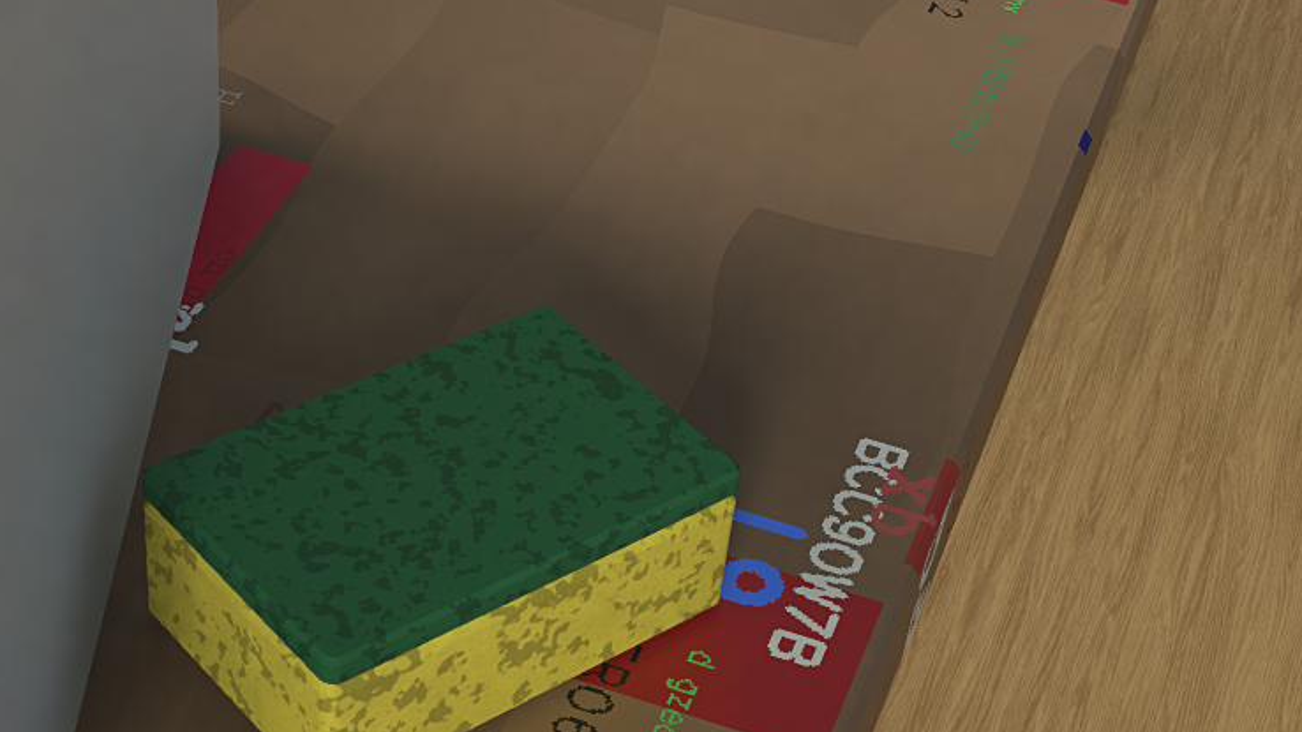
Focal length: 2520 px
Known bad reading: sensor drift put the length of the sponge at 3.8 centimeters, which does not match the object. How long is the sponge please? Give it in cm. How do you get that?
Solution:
Depth ≈ 43.8 cm
Opposite edges: (193, 656), (675, 412)
Size in pixels = √((675 - 193)² + (656 - 412)²) = 540 px
Real size = depth × size in pixels / focal length = 43.8 × 540 / 2520 = 9.4 cm
